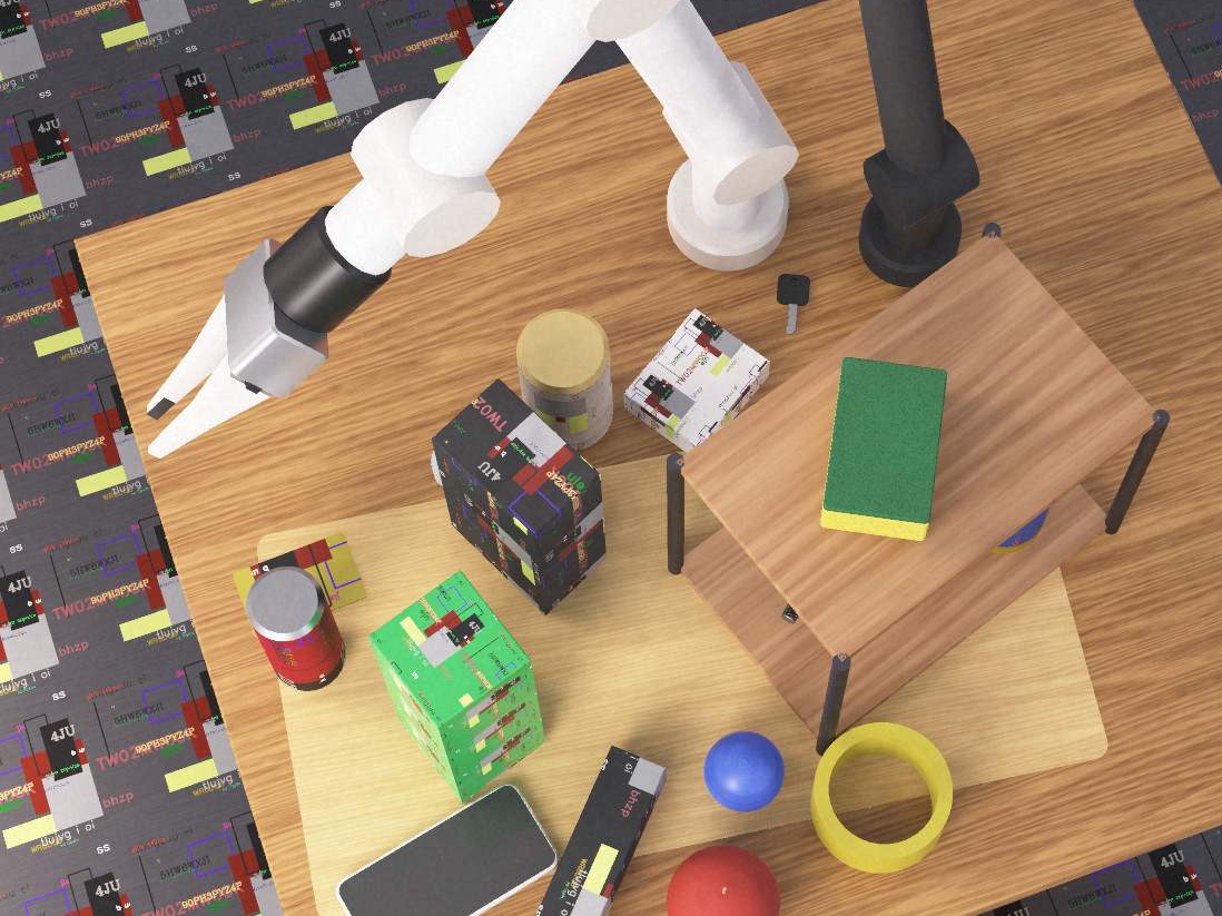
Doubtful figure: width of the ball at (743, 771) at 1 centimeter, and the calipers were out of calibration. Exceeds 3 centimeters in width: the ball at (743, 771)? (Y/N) Y
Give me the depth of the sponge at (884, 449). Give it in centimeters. 174 centimeters
